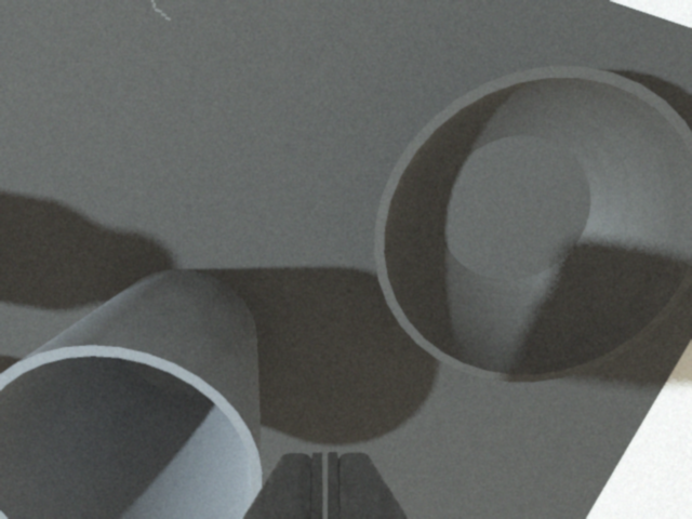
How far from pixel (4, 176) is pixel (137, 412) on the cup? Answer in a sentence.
As the crow flies, pixel (137, 412) on the cup to pixel (4, 176) is 97 millimetres.

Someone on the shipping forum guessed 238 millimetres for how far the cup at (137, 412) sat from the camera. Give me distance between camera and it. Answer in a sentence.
The distance between the lens and the cup at (137, 412) is 222 millimetres.

